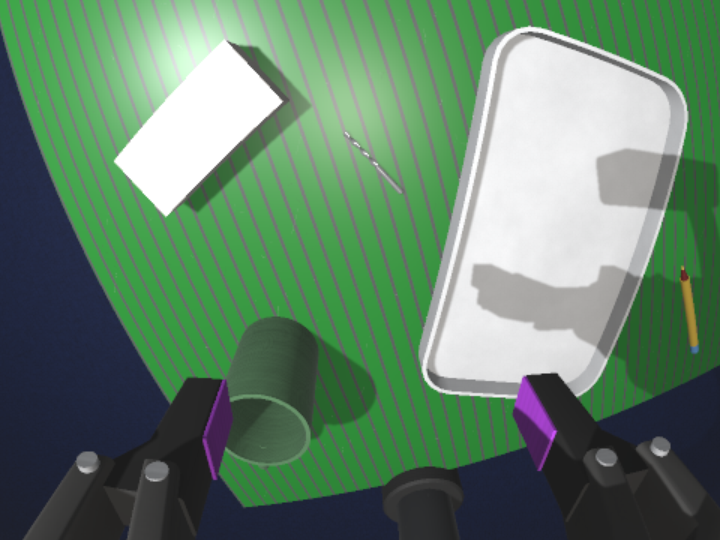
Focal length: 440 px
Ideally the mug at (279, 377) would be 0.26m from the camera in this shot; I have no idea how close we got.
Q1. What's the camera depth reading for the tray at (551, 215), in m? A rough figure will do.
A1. 0.32

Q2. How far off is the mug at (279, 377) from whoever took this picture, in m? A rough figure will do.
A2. 0.28

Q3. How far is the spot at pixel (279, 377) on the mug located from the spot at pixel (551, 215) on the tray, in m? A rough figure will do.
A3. 0.24

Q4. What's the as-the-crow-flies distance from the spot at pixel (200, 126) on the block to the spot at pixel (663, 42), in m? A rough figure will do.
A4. 0.36

